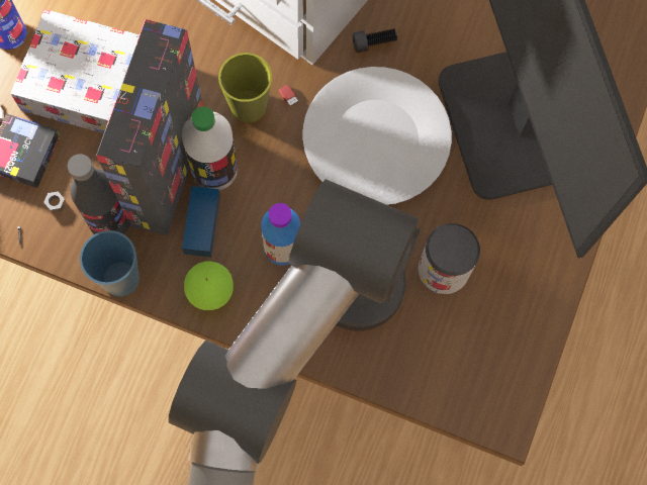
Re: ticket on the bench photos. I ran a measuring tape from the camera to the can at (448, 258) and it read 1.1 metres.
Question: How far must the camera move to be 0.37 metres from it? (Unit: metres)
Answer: Going by the figure you gave, it's 0.73 metres.

